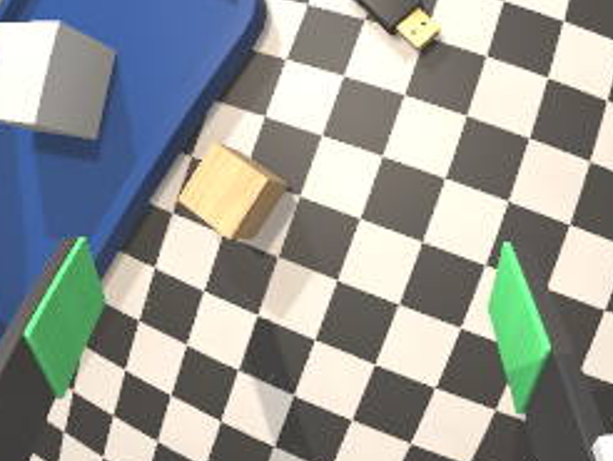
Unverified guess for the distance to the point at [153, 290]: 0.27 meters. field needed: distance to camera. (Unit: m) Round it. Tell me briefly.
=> The z-distance from the camera to the point at [153, 290] is 0.22 meters.
